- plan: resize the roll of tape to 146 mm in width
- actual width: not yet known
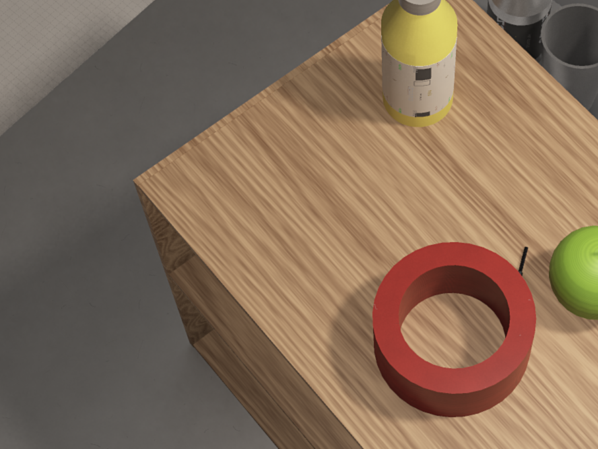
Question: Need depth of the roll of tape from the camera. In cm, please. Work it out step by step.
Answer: True span ~ 10.9 cm
Opposite edges: (373, 329), (535, 329)
Apparent span = 535 - 373 = 162 px
Focal length ~ 1450 px
Depth = focal length * true span / apparent span = 1450 * 10.9 / 162 = 97.6 cm
